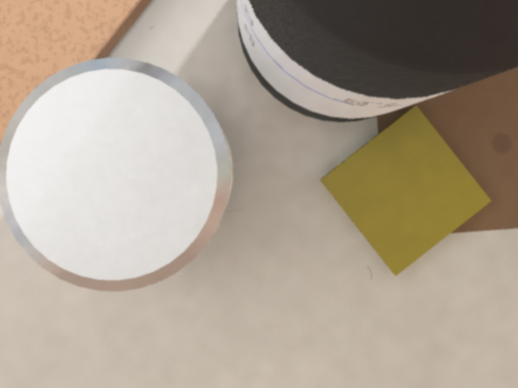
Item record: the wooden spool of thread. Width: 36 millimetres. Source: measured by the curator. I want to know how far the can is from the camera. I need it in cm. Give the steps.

Physical size ≈ 7.3 cm
Edge pixels: (5, 131), (221, 217)
Size in pixels = √((221 - 5)² + (217 - 131)²) = 232 px
Focal length ≈ 1020 px
Depth = focal length × physical size / size in pixels = 1020 × 7.3 / 232 = 32.1 cm
